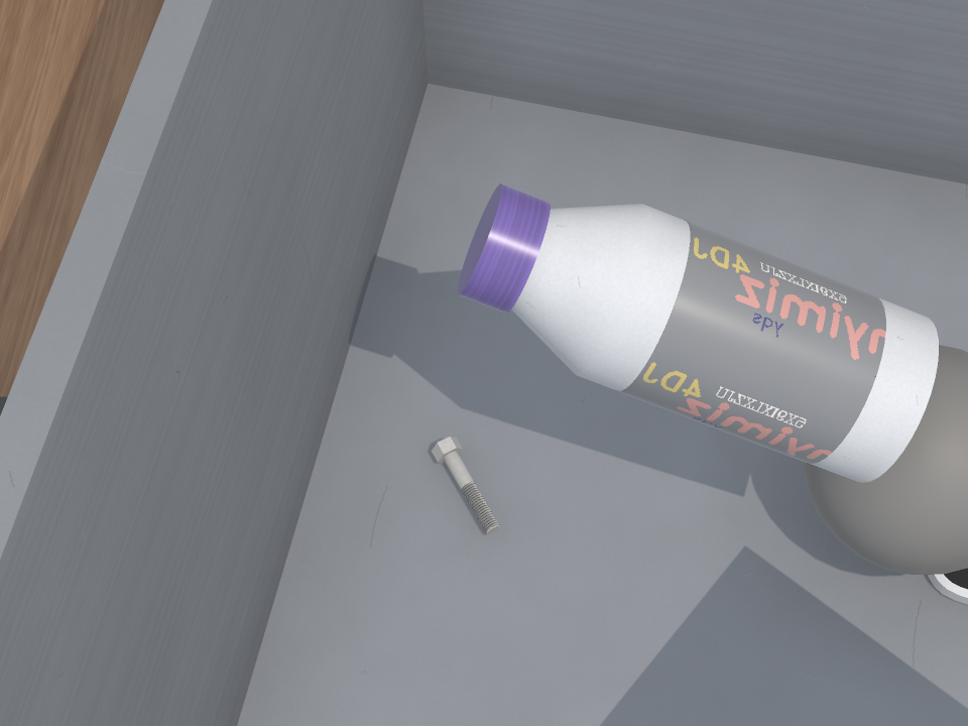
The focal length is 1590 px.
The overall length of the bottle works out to 121 millimetres.
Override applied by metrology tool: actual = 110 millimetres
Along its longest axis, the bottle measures 110 millimetres.
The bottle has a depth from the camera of 351 millimetres.
